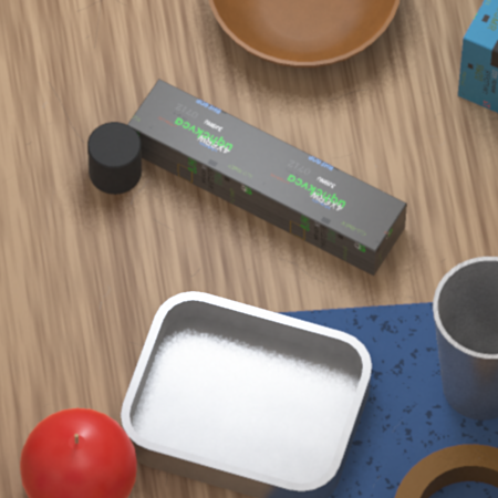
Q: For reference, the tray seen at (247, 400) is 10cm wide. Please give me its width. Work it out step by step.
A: Actual size = 10.0 cm (as stated)
Answer: 10.0 cm
